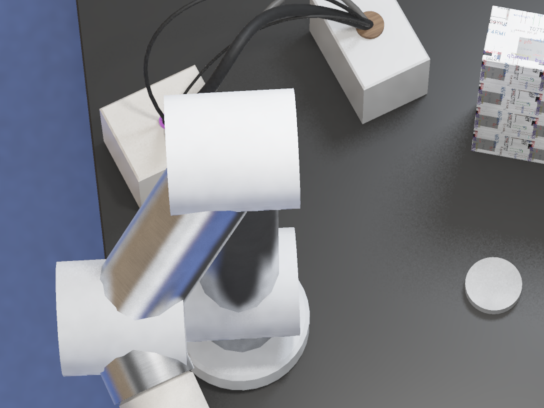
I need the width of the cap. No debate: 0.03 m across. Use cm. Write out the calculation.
True span = 3.0 cm, as given
There's nothing to calculate: the width is 3.0 cm.
